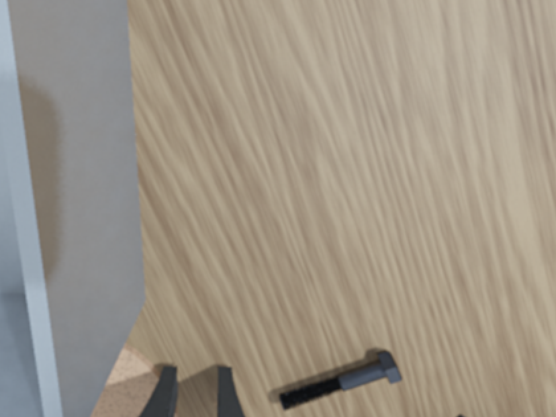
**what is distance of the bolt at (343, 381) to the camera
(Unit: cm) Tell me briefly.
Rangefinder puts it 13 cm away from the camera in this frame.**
Based on your figure, 13 cm.

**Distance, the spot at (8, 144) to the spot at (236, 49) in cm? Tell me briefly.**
It comes to 7.1 cm.

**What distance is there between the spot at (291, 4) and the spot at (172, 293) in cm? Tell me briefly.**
Straight line: 9 cm.

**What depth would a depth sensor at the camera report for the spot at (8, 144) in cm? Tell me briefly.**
The depth is 5.2 cm.

